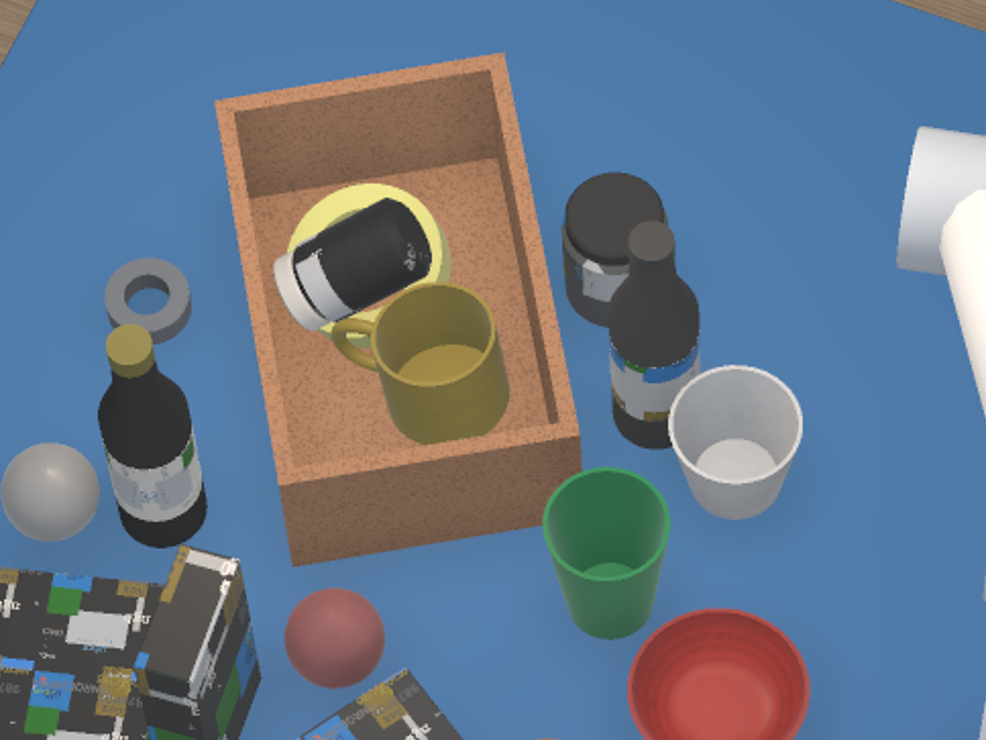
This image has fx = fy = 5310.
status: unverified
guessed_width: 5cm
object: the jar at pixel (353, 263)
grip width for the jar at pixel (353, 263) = 6cm.
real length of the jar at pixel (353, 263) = 10cm.
